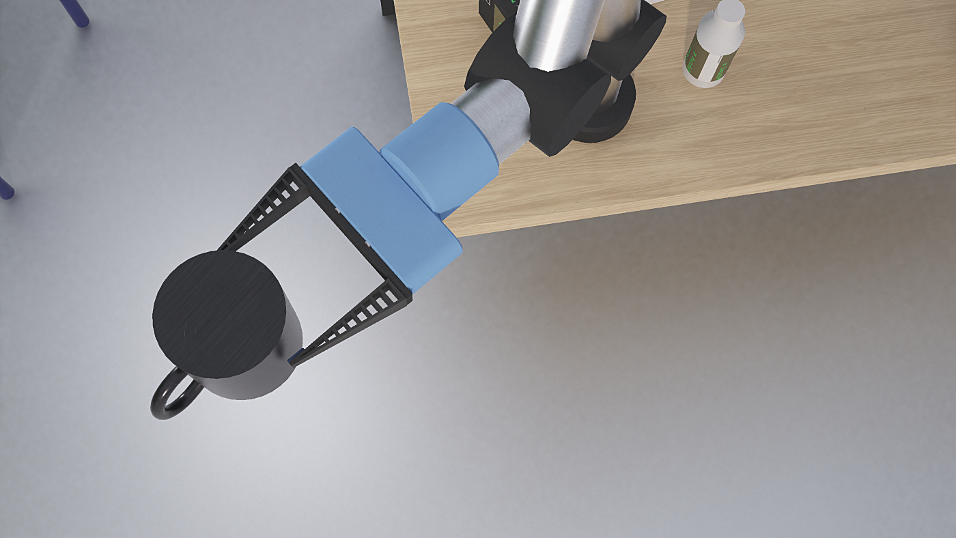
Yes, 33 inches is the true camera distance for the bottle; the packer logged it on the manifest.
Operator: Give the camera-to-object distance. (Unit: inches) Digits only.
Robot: 33
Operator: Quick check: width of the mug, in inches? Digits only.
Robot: 2.7
